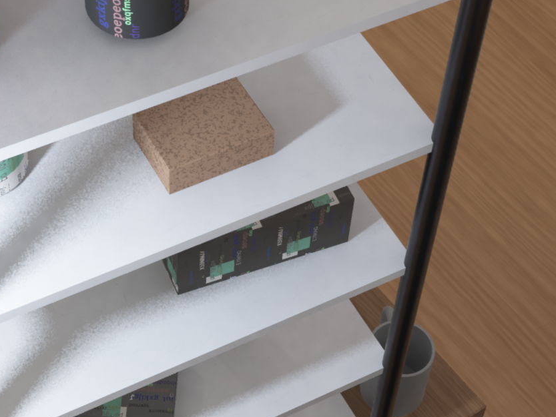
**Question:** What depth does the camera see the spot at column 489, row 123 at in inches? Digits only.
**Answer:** 112.4

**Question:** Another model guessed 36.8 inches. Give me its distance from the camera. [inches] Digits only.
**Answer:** 112.4

